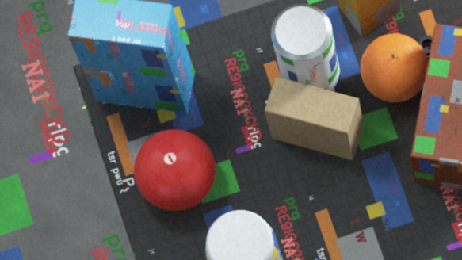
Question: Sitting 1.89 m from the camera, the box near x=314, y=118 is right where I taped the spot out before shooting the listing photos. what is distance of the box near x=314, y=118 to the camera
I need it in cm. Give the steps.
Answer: Distance from the camera = 189.0 cm (given)
There's nothing to calculate: the depth is 189.0 cm.
